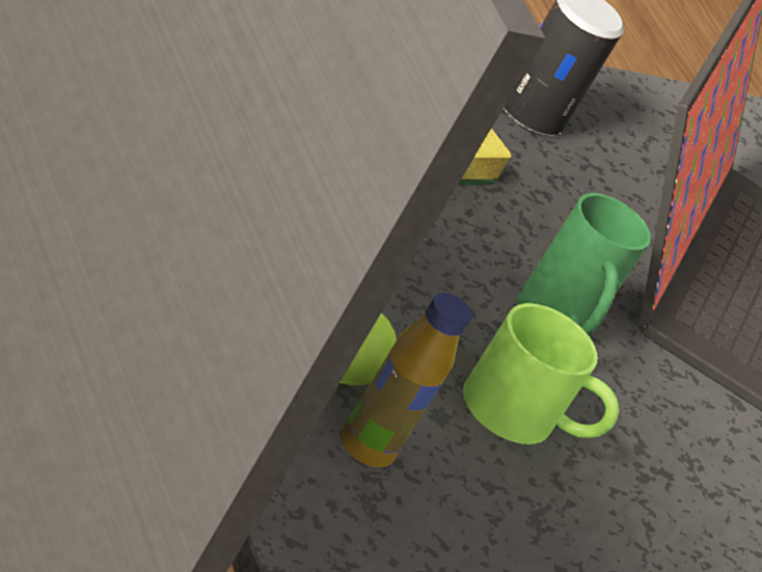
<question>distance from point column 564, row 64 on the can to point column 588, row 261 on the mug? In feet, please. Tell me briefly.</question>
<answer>About 1 foot apart.</answer>
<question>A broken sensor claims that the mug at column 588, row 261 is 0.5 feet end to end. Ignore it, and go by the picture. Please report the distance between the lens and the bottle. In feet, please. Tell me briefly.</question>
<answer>Close to 5.7 feet.</answer>
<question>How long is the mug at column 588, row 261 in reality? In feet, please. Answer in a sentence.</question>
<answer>That's around 0.3 feet.</answer>
